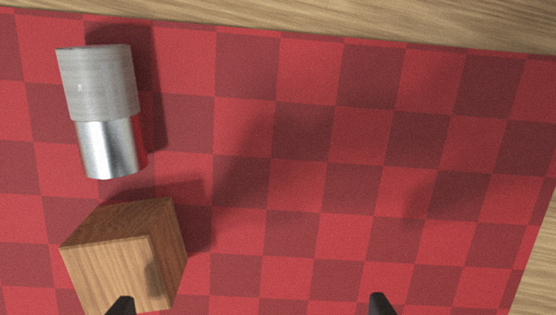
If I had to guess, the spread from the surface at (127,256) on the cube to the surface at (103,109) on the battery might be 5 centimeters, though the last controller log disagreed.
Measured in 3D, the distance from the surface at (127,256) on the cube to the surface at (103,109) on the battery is 5.8 centimeters.
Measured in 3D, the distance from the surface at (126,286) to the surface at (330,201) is 9.8 centimeters.
